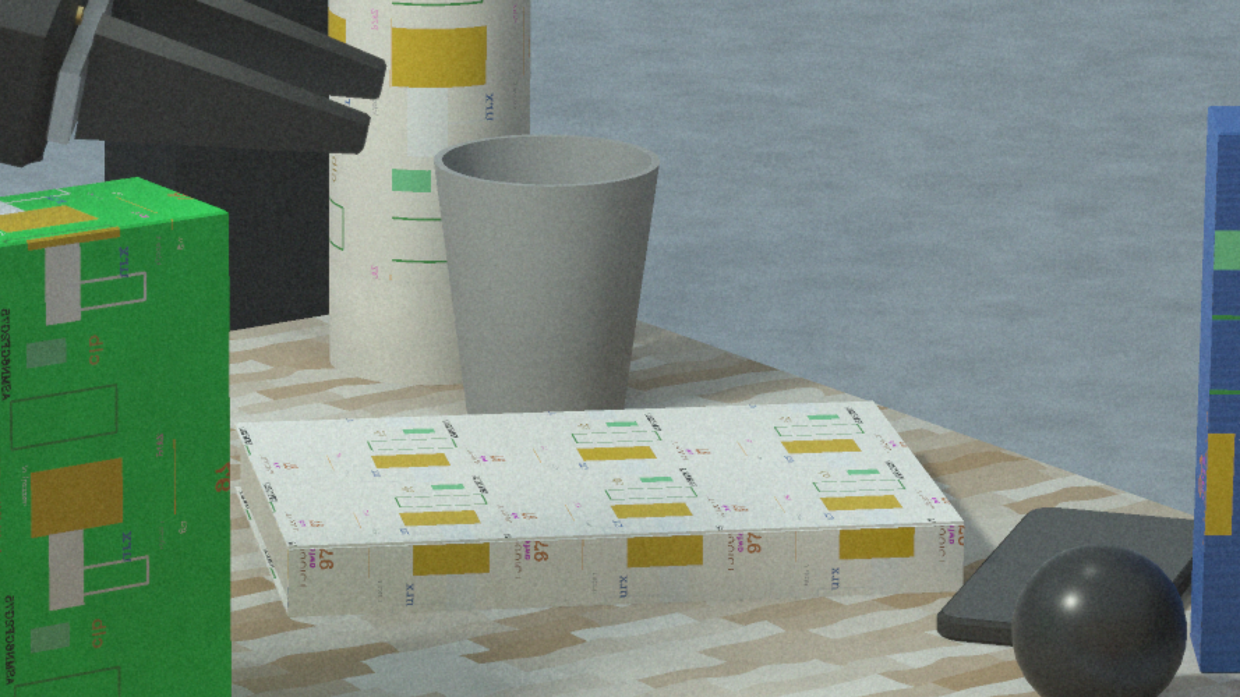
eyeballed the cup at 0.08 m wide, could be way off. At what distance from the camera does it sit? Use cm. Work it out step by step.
Physical size ≈ 7.1 cm
Endpoints: (449, 276), (643, 269)
Apparent size = √((643 - 449)² + (276 - 269)²) = 194 px
Focal length ≈ 7330 px
Distance = focal length · physical size / apparent size = 7330 · 7.1 / 194 = 268.3 cm
